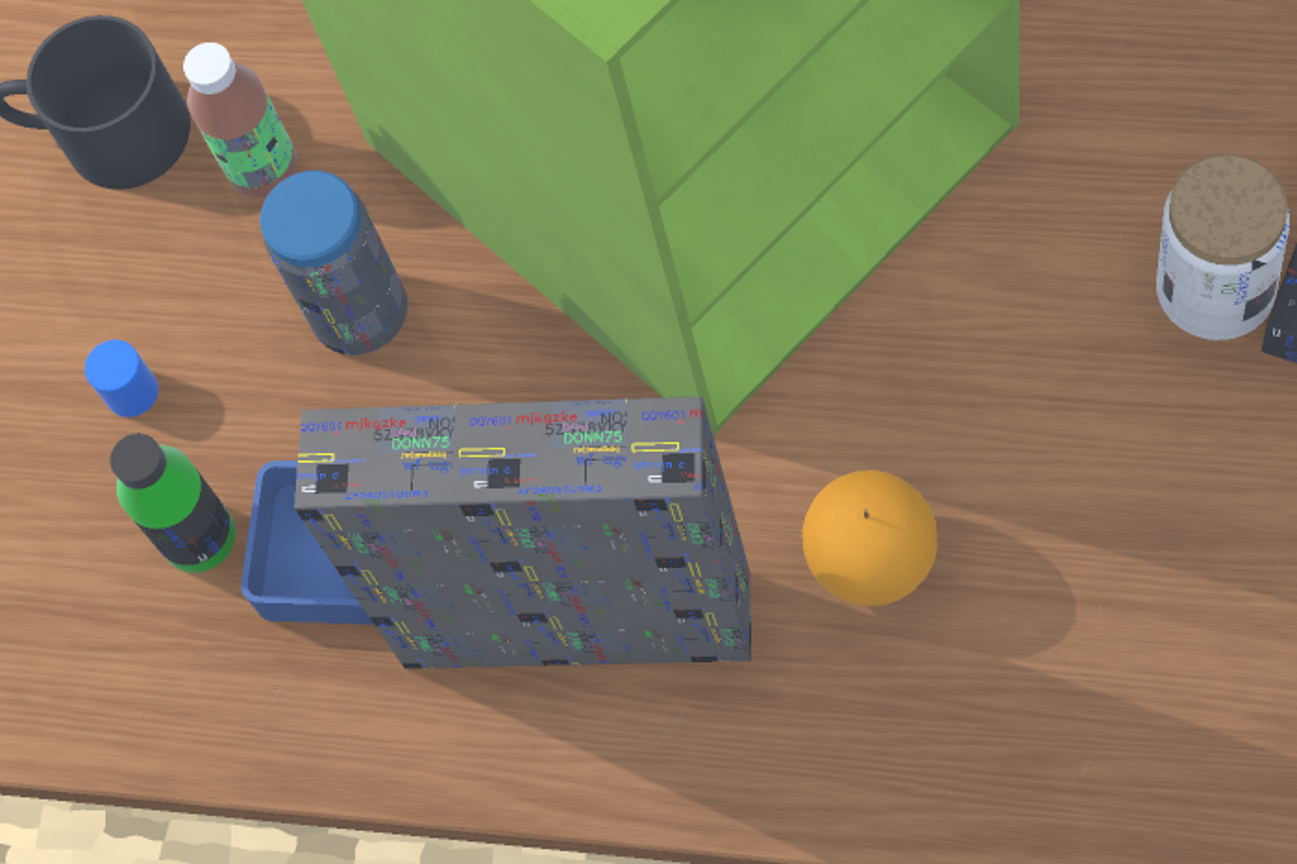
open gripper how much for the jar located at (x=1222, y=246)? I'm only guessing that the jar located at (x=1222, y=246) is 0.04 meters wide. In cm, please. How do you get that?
Distance from the camera ≈ 159.2 cm
Edges: (1160, 239), (1283, 254)
Apparent size = √((1283 - 1160)² + (254 - 239)²) = 124 px
Focal length ≈ 2720 px
True size = distance from the camera · apparent size / focal length = 159.2 · 124 / 2720 = 7.3 cm
